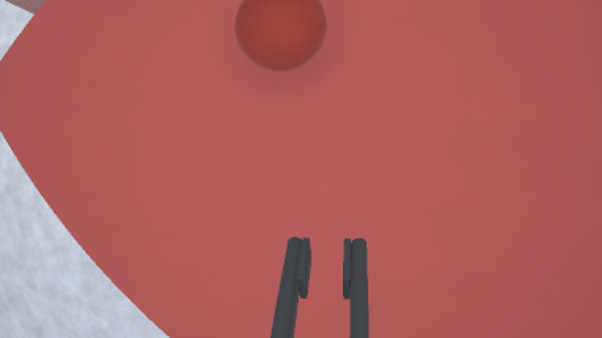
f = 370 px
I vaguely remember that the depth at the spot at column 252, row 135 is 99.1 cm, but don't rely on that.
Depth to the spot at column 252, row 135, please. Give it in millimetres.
307 mm.
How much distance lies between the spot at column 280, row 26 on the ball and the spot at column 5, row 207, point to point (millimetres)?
1224 mm.
